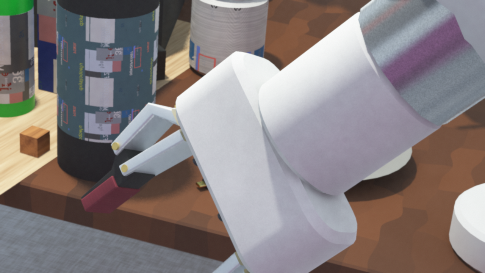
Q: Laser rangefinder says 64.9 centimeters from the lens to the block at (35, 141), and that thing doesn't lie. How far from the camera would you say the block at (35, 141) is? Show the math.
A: Depth = 64.9 cm (your figure)
No estimate is needed, so the answer is 64.9 cm.
